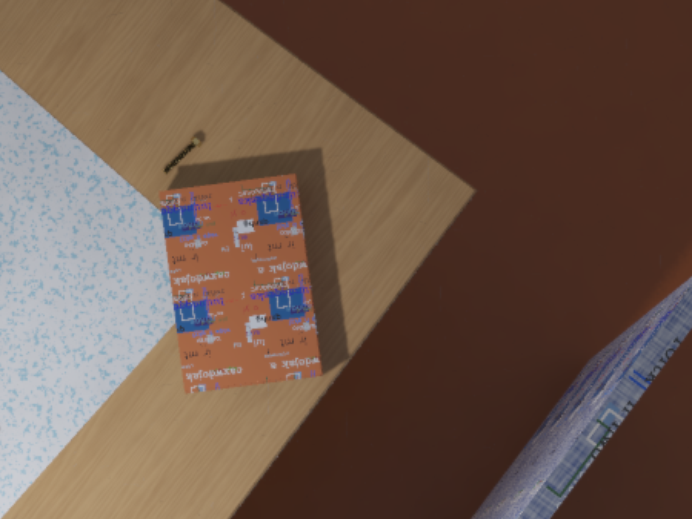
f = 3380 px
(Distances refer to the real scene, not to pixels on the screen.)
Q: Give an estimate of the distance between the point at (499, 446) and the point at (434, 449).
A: Approx. 0.07 metres
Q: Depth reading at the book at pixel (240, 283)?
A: Approx. 2.98 metres
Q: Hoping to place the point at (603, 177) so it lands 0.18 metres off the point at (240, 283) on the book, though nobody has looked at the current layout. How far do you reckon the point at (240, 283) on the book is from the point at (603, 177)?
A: Approx. 0.8 metres
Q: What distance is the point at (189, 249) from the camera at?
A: Approx. 2.98 metres
